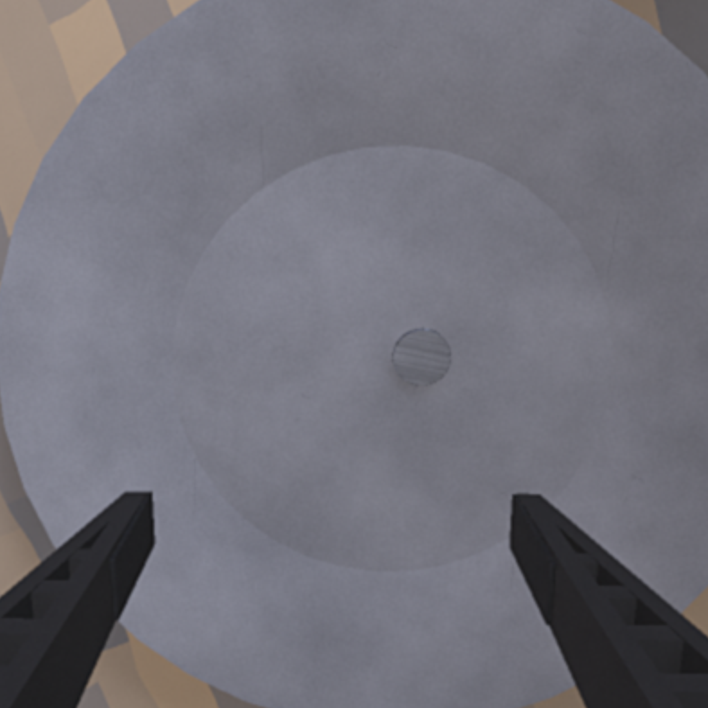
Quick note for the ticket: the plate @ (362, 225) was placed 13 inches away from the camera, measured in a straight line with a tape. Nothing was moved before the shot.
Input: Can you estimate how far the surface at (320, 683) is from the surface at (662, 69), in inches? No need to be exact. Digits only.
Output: 12
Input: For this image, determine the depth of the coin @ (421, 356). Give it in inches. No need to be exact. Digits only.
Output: 13
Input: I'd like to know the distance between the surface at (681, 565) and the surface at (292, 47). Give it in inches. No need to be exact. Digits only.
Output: 11
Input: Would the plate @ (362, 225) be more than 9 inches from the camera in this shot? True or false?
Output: true
